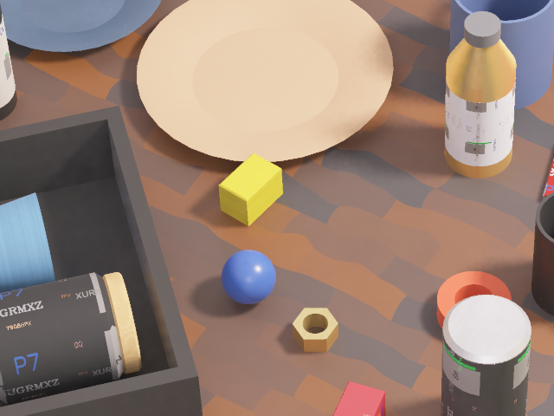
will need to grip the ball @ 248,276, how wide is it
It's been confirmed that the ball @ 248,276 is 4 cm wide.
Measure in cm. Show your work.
True span = 4.0 cm (as stated)
There's nothing to calculate: the width is 4.0 cm.
